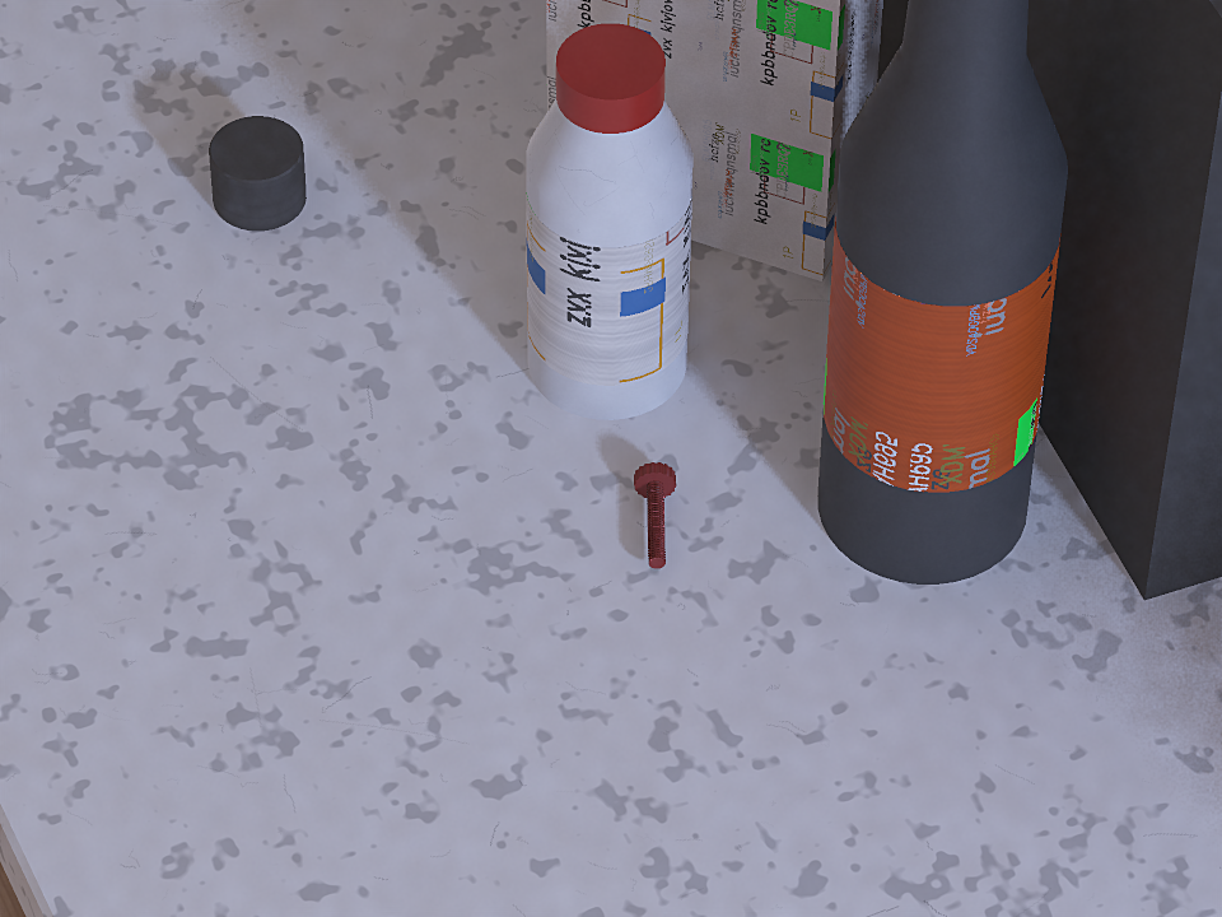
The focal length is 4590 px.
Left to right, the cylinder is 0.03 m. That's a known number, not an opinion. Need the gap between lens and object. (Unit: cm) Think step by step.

True span = 3.0 cm (your figure)
Endpoints: (211, 176), (304, 170)
Span in the image = √((304 − 211)² + (176 − 170)²) = 93 px
Depth = focal length × true span / span in the image = 4590 × 3.0 / 93 = 148.1 cm
